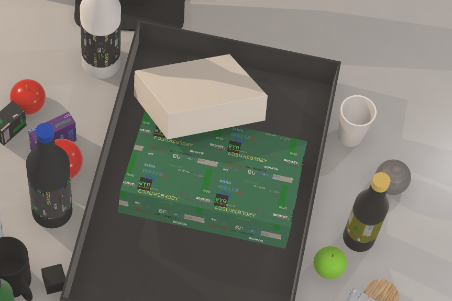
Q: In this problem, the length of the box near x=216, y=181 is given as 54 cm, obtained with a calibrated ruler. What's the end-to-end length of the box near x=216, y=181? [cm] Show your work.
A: Actual size ~ 54.0 cm (as stated)
Answer: 54.0 cm
